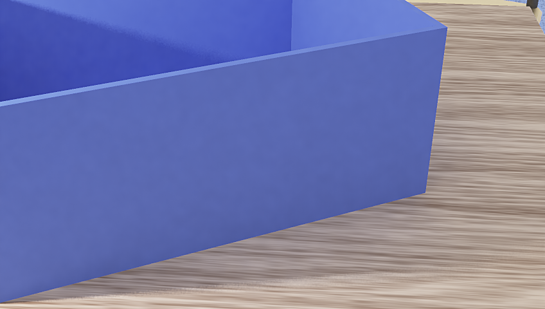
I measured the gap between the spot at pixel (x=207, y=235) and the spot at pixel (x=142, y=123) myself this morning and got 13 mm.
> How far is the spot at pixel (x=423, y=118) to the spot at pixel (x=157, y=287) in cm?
My estimate is 27.8 cm.
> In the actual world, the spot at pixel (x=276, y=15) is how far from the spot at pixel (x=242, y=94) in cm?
34.1 cm
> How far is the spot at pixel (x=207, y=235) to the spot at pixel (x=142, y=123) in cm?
That 13 mm doesn't fit this picture. I'd estimate 13 cm.
